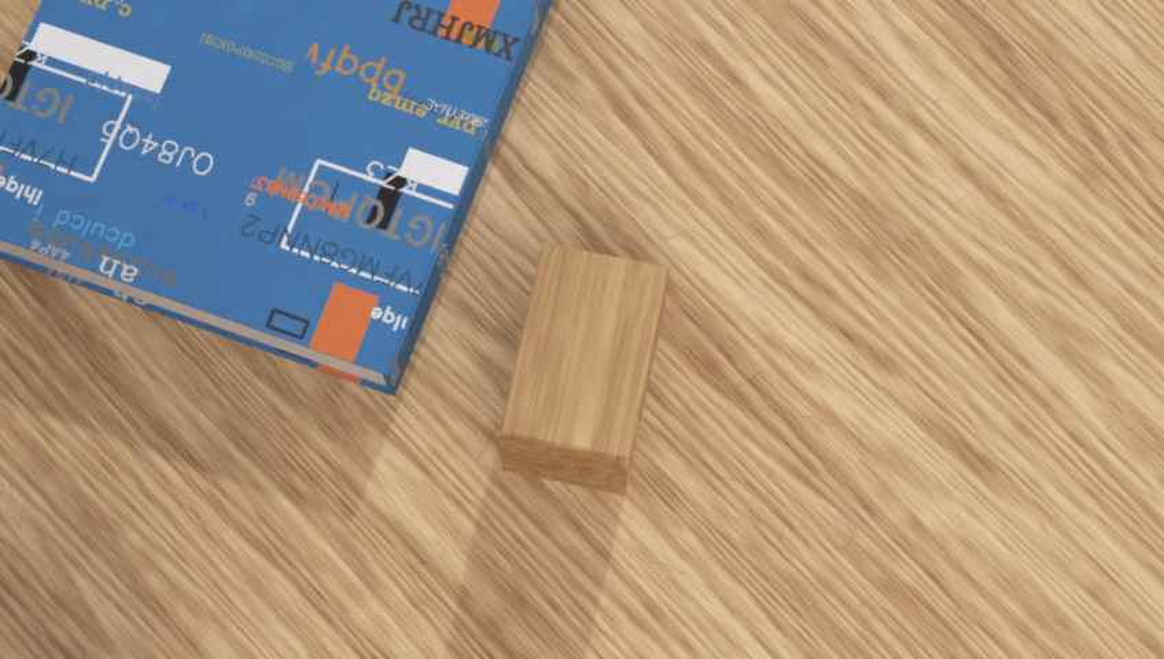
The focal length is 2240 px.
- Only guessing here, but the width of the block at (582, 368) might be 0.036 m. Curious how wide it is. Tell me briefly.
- That'd be about 0.039 m.
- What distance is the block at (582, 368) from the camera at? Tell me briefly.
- I'd estimate 0.655 m.
